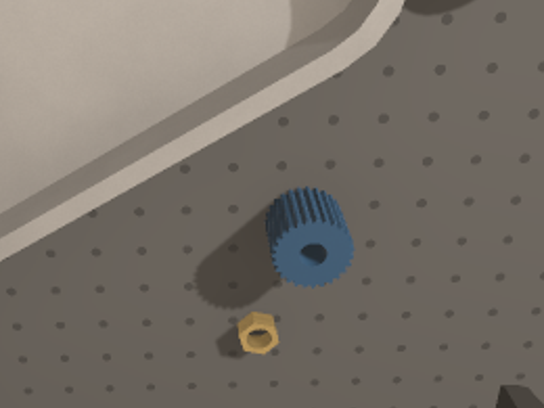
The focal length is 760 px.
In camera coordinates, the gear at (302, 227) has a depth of 23 cm.
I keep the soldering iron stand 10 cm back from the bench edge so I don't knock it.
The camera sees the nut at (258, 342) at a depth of 28 cm.
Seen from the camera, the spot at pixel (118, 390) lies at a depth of 29 cm.
